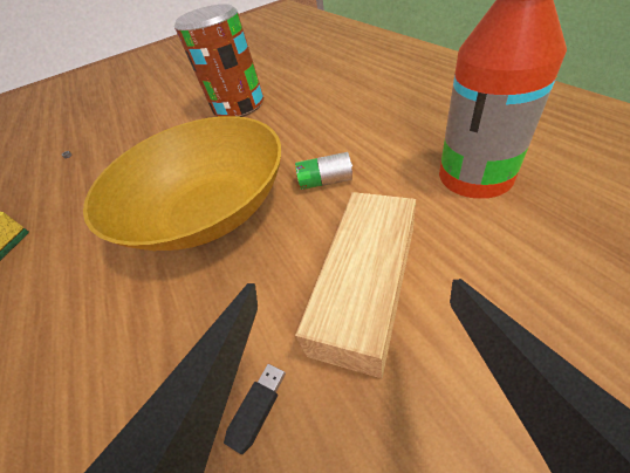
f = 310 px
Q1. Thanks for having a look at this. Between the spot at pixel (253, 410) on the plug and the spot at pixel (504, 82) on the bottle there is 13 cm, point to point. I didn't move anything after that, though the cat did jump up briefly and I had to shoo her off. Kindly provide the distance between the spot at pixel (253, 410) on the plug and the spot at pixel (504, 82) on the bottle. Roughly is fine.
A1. According to the information above, 13 cm.

